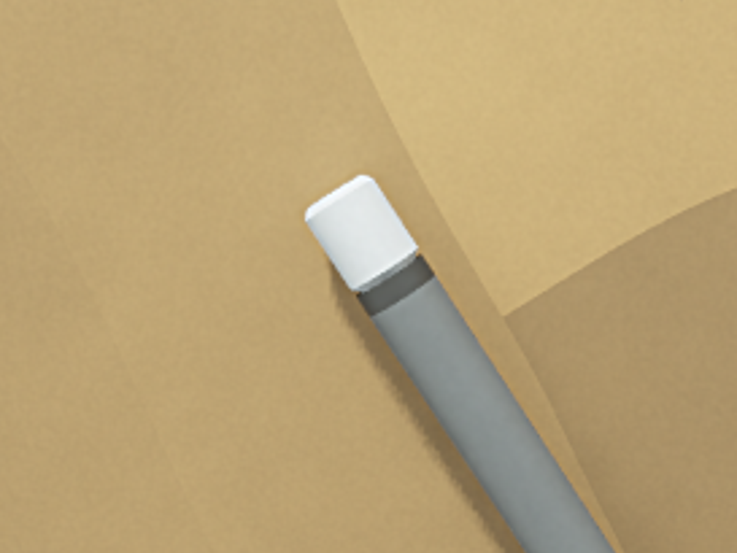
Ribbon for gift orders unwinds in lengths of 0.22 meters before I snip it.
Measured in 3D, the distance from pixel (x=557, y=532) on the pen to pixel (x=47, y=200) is 0.076 meters.
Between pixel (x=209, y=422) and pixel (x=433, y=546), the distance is 0.033 meters.
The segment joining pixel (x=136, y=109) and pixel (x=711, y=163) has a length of 0.072 meters.
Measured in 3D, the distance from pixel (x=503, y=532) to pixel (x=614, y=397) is 0.023 meters.
